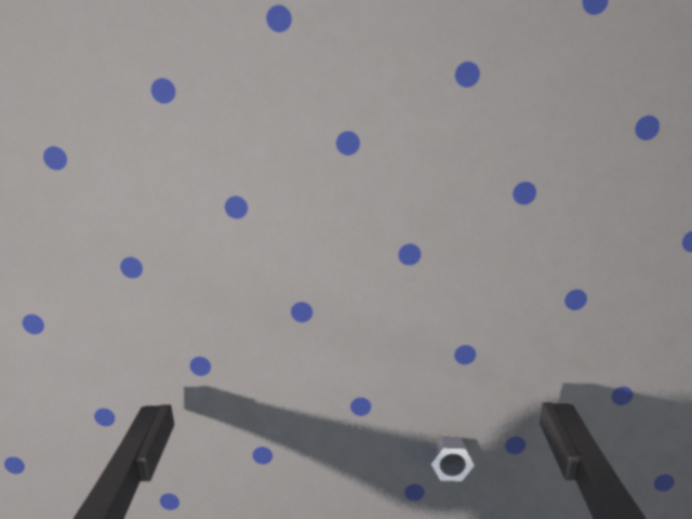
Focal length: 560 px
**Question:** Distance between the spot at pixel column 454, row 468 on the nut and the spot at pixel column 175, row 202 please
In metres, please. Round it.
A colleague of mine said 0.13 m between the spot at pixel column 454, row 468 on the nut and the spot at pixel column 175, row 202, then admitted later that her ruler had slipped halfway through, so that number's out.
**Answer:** 0.1

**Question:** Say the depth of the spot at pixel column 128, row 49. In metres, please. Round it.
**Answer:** 0.12

